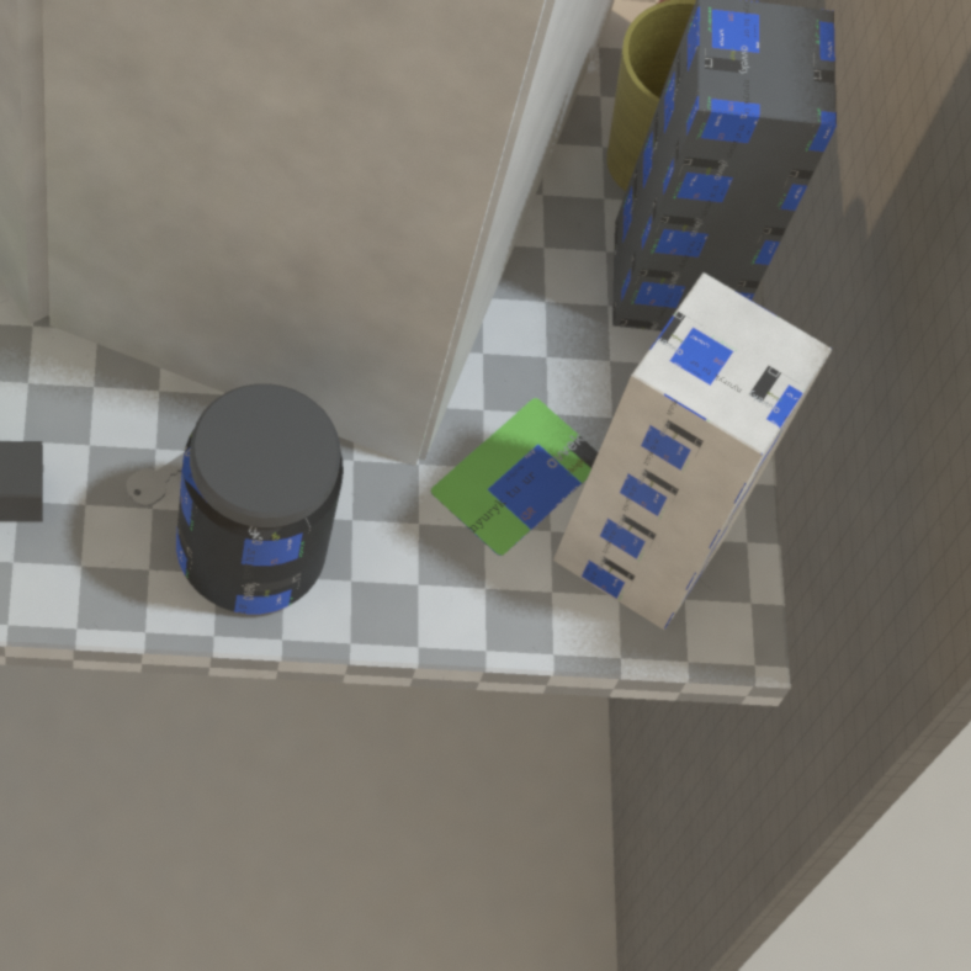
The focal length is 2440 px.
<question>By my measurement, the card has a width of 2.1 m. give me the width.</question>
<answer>That 2.1 m doesn't fit this picture. I'd estimate 2.1 inches.</answer>
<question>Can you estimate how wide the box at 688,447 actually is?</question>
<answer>About 2.9 inches.</answer>
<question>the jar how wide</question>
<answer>Maybe 3.1 inches.</answer>
